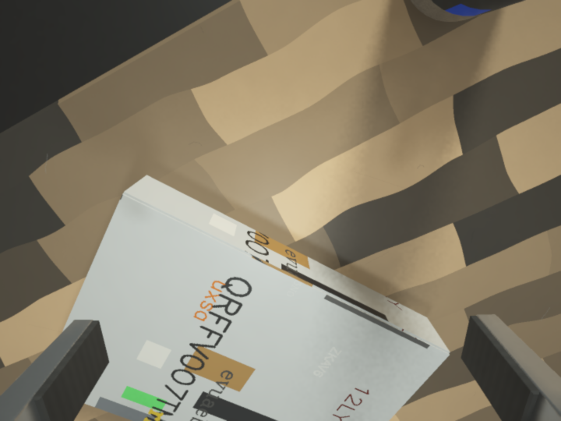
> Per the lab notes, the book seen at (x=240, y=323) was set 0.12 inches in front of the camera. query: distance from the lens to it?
It looks closer to 6.8 inches, so I'd double-check that 0.12 inches.
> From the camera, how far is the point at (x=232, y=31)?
6 inches.
